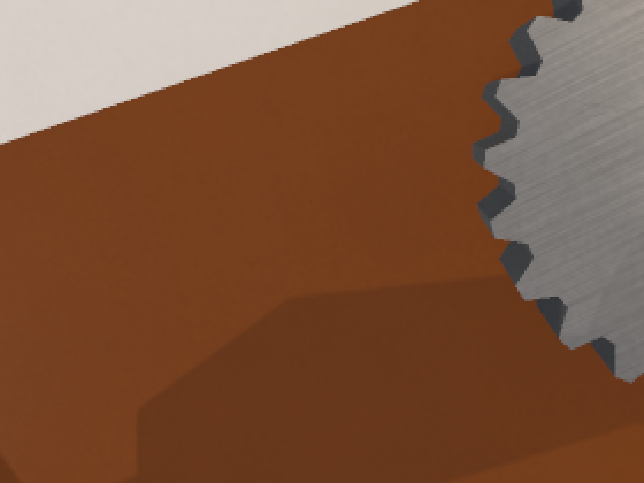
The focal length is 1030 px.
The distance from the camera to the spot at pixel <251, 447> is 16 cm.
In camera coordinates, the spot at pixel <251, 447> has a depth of 16 cm.
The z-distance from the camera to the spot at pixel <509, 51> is 14.9 cm.
